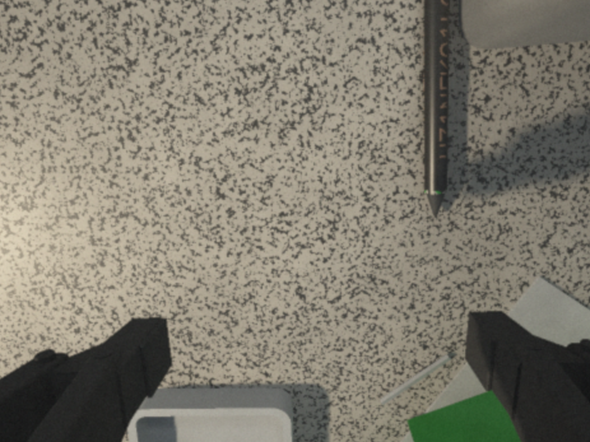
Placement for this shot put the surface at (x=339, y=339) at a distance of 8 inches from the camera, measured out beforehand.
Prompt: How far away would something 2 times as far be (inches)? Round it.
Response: 16 inches

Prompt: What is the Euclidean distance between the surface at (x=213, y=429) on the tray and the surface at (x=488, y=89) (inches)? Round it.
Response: 9 inches

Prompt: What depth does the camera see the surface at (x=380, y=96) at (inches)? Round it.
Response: 7 inches

